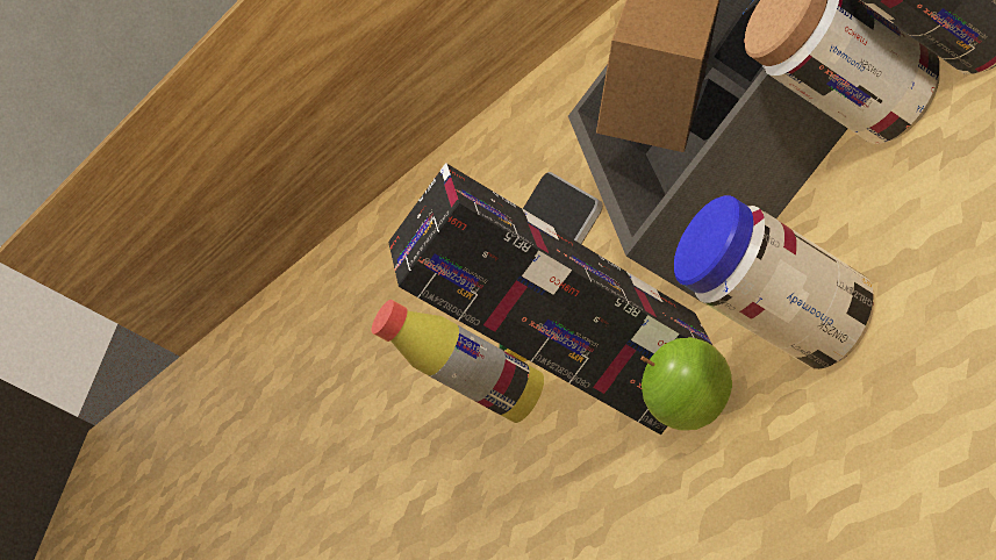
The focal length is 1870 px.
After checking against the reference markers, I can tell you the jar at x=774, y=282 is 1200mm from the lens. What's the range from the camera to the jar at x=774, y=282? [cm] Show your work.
Depth = 120.0 cm (your figure)
Answer: 120.0 cm
